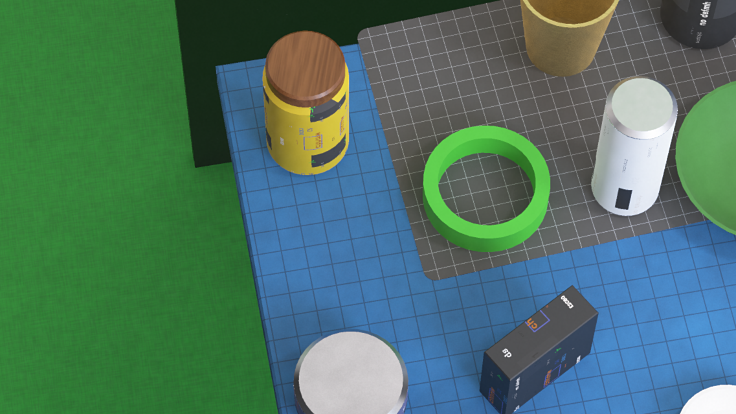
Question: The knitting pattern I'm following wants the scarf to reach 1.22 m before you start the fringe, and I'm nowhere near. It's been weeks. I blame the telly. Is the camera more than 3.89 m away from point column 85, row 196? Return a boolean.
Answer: false

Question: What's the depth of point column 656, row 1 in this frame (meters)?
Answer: around 2.06 m

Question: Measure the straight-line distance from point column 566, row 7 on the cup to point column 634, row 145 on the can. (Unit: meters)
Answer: around 0.21 m

